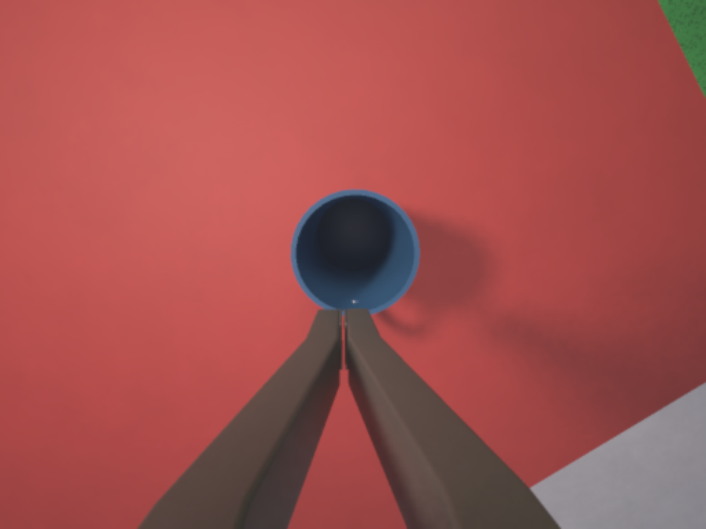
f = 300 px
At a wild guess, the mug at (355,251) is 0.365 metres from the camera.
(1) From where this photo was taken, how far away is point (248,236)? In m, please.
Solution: Maybe 0.274 metres.
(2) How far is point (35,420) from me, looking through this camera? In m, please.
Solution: 0.309 metres.
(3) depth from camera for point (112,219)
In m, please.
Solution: 0.269 metres, roughly.
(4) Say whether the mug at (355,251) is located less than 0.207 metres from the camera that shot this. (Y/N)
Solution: N
